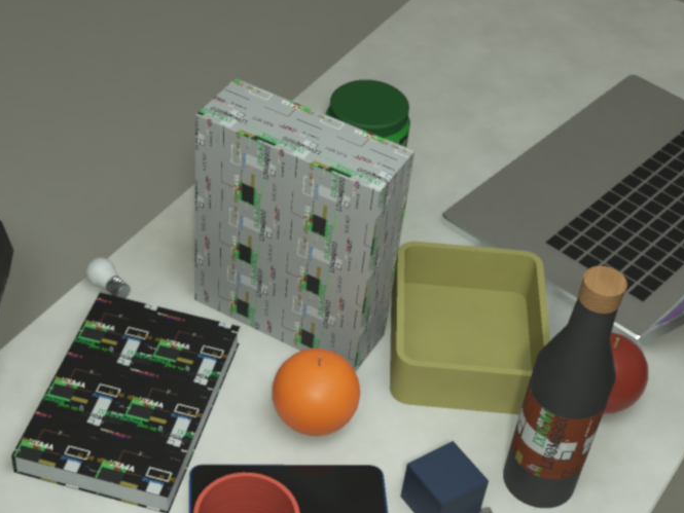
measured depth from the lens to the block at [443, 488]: 39.1 inches
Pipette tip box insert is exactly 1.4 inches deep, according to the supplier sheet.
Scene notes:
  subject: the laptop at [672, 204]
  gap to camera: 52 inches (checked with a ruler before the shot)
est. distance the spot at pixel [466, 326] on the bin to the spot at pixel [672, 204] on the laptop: 11.1 inches
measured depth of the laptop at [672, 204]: 52 inches
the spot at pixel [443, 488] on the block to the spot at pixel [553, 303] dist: 11.4 inches
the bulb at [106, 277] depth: 45.8 inches
